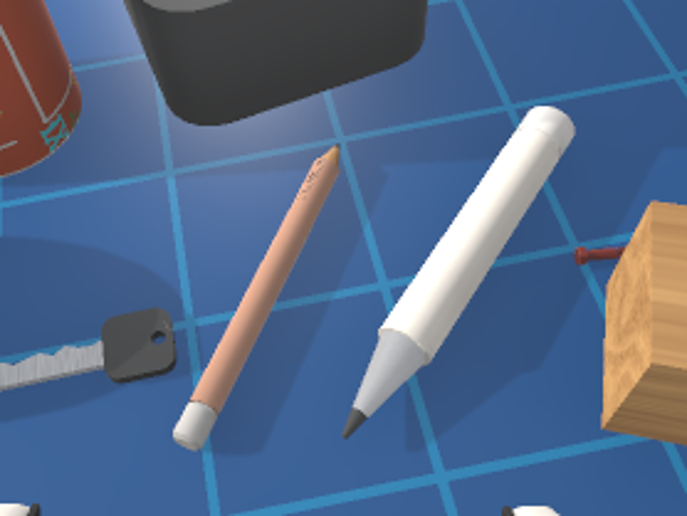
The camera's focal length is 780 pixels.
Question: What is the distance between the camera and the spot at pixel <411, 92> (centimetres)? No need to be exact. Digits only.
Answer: 25

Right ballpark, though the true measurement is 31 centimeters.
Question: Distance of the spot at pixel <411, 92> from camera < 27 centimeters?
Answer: no

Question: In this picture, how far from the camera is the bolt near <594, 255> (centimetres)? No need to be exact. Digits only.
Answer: 26

